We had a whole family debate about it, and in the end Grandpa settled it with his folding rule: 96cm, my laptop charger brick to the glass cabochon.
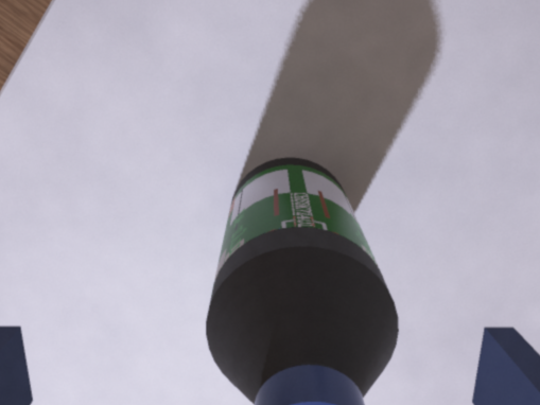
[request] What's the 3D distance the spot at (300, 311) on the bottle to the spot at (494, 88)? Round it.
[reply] Approx. 17cm.
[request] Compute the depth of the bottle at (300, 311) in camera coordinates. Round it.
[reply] Approx. 14cm.
